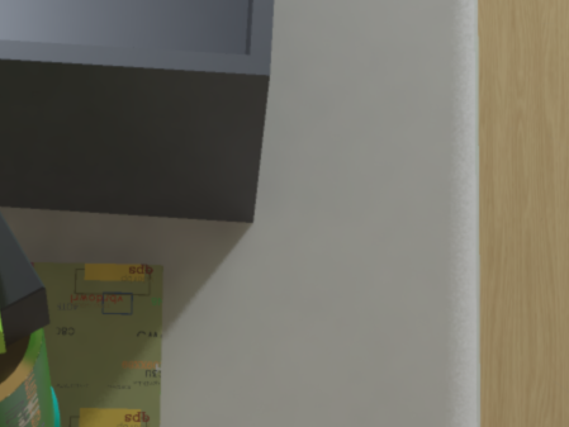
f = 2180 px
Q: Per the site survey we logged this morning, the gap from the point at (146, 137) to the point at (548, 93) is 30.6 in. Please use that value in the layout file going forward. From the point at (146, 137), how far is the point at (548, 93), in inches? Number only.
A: 30.6
